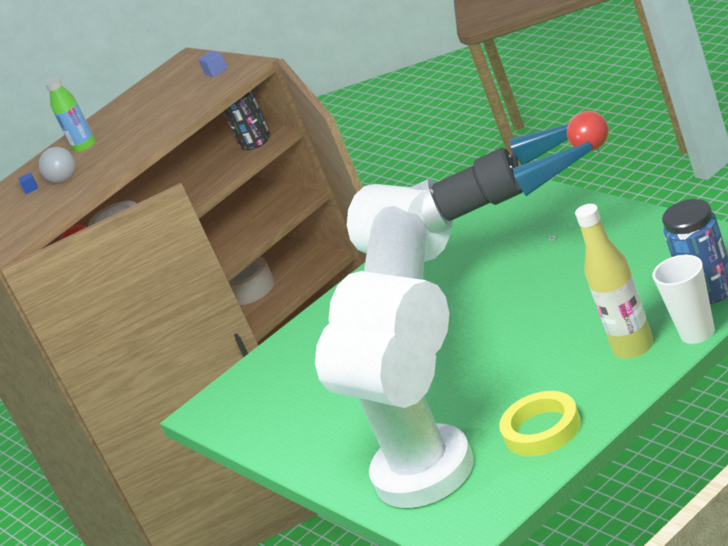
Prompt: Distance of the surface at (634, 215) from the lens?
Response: Maybe 2.84 metres.

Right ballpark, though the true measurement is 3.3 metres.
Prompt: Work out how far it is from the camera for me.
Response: The camera is 3.3 metres from the surface at (634, 215).

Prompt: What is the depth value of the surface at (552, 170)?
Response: 3.07 metres from the camera.

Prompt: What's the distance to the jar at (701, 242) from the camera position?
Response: 2.92 metres from the camera.

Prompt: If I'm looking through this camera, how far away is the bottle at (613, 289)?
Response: 2.87 metres from the camera.

